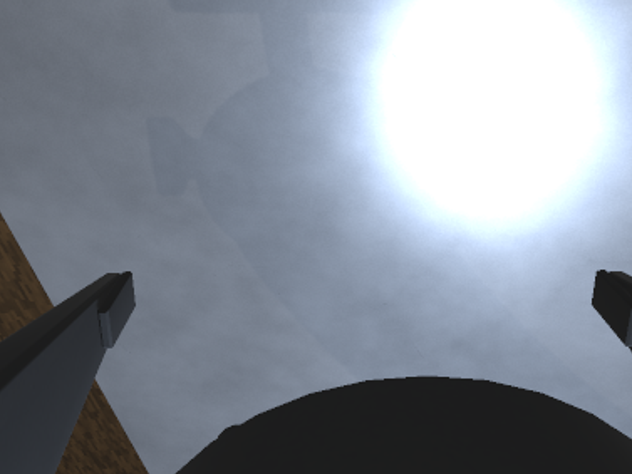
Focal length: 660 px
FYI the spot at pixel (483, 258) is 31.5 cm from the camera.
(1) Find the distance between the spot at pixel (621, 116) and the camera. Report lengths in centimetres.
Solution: about 25.6 cm
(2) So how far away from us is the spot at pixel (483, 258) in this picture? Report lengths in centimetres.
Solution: 31.5 cm
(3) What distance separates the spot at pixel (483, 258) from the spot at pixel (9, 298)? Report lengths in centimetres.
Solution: about 145.7 cm
